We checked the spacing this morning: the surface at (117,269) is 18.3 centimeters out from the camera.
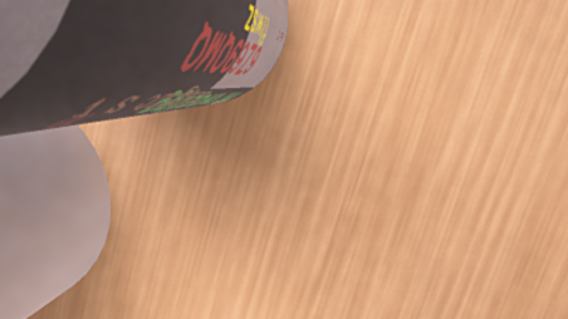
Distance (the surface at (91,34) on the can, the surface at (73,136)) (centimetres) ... 12.6
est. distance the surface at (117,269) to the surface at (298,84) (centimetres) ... 9
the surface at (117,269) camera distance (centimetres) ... 18.3
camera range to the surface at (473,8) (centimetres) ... 15.3
